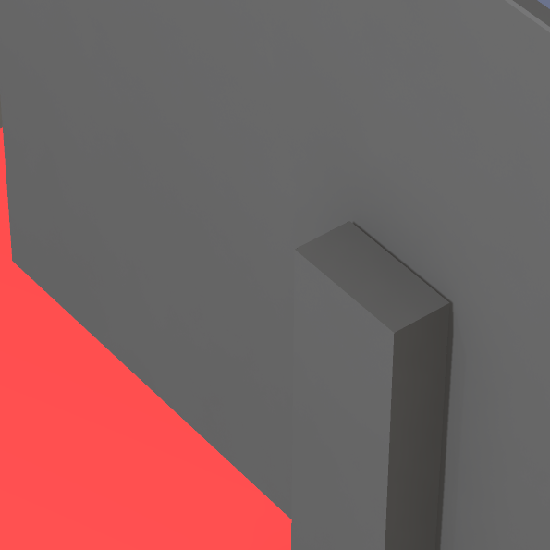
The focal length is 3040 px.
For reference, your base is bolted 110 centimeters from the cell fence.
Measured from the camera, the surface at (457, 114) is 100 centimeters away.
